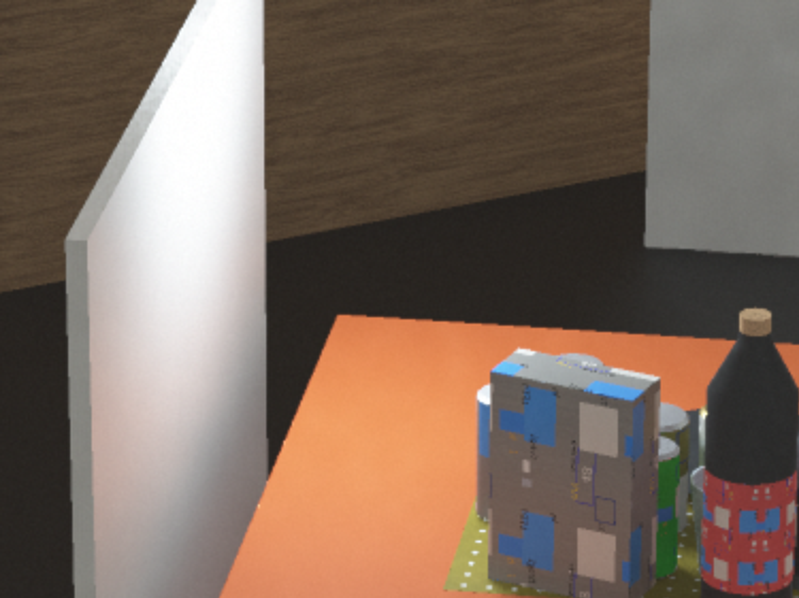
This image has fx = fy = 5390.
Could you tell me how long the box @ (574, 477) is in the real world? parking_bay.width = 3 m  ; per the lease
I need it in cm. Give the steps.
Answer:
Depth ~ 517.0 cm
Endpoints: (570, 595), (576, 361)
Span in pixels = sqrt((576 - 570)**2 + (595 - 361)**2) = 234 px
Actual span = depth * span in pixels / focal length = 517.0 * 234 / 5390 = 22.4 cm
